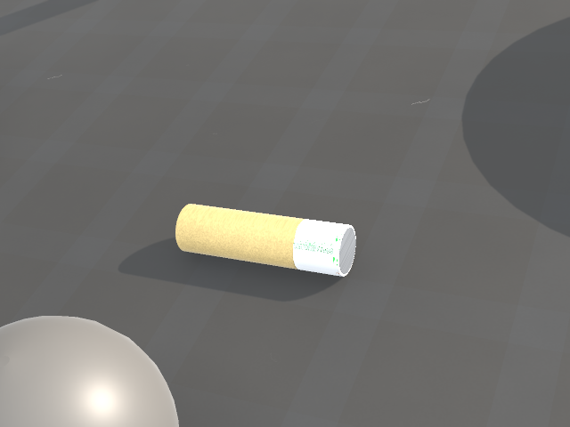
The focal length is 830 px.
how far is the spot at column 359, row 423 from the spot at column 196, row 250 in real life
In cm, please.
Approx. 9.7 cm

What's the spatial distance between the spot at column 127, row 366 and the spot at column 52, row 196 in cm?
Approx. 17.5 cm

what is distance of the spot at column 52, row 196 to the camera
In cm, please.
Approx. 36.4 cm

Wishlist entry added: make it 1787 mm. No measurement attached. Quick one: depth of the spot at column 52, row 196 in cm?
Approx. 36.4 cm

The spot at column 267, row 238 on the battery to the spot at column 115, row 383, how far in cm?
Approx. 10.4 cm

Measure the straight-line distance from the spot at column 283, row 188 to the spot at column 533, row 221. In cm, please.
Approx. 10 cm

